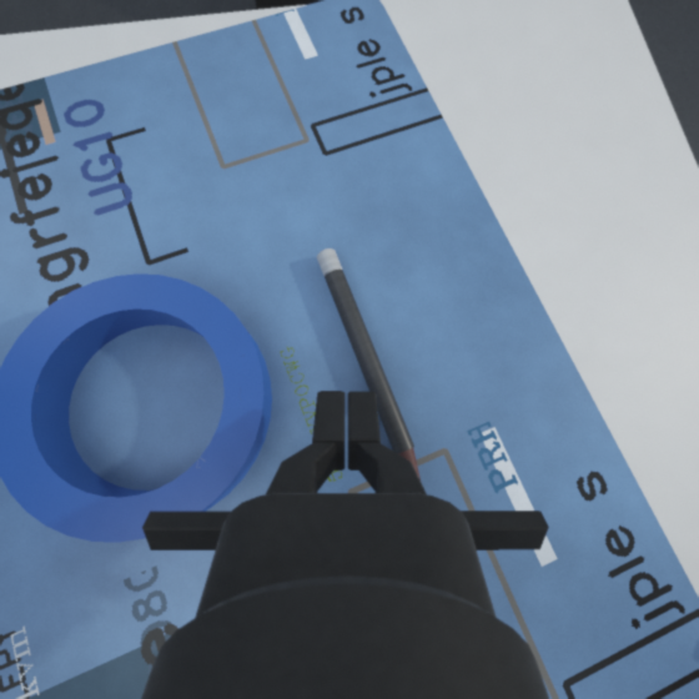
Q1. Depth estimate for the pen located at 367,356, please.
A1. Somewhere near 0.187 m.

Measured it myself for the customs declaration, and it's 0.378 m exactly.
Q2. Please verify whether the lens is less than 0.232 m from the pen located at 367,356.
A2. No.

